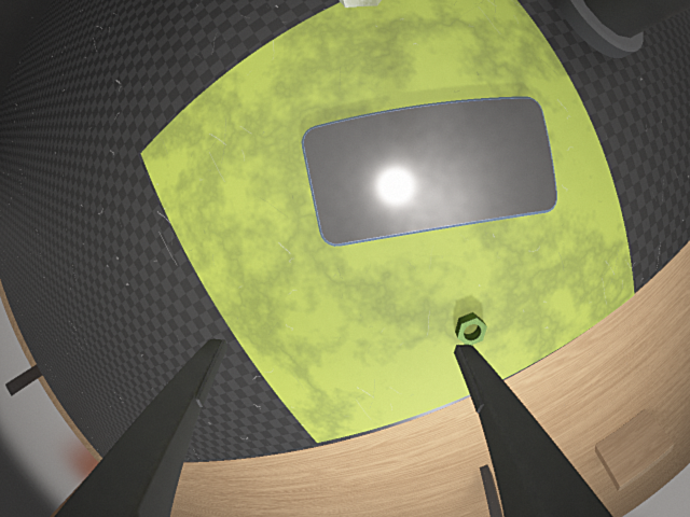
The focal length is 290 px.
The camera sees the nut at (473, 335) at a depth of 7.2 inches.
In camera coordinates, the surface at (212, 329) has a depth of 8.7 inches.
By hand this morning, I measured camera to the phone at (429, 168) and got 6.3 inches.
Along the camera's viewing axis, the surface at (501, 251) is 6.8 inches out.
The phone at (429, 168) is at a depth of 6.3 inches.
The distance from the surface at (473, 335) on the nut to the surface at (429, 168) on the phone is 4.6 inches.
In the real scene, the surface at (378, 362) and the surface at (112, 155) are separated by 12 inches, point to point.
